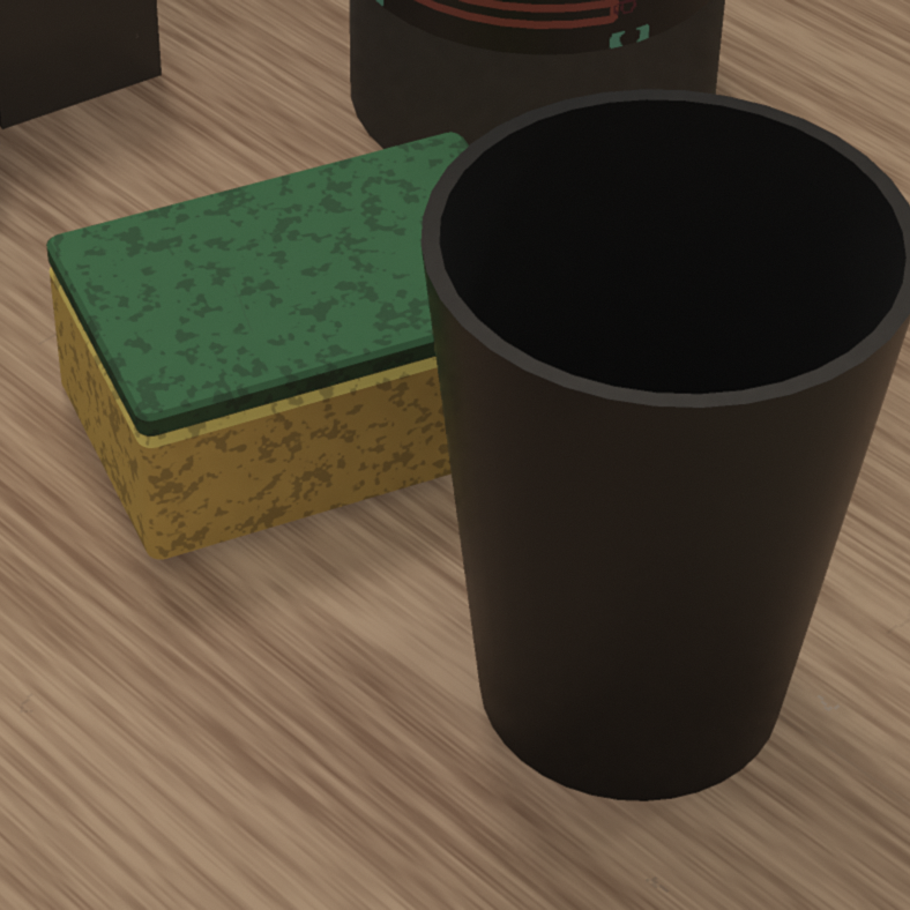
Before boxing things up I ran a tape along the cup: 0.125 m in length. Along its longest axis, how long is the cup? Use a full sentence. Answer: The span of the cup along its longest direction is 0.125 m.
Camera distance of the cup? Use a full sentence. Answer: Along the camera's viewing axis, the cup is 0.434 m out.
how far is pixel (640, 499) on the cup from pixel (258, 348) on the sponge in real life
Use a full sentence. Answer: The distance from pixel (258, 348) on the sponge to pixel (640, 499) on the cup is 0.119 m.
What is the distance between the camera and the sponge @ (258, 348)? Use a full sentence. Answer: The sponge @ (258, 348) has a depth from the camera of 0.53 m.
